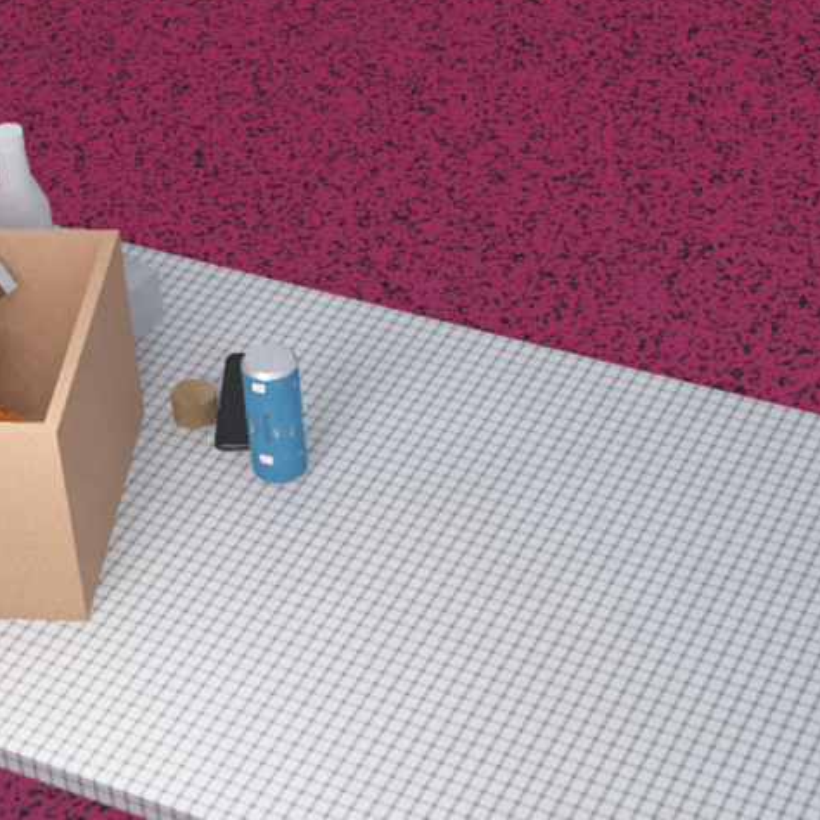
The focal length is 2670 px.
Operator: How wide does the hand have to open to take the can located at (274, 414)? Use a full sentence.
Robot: The width across the can located at (274, 414) works out to 0.05 metres.
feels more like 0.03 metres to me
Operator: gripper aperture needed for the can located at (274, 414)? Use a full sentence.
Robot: The width across the can located at (274, 414) works out to 0.05 metres.
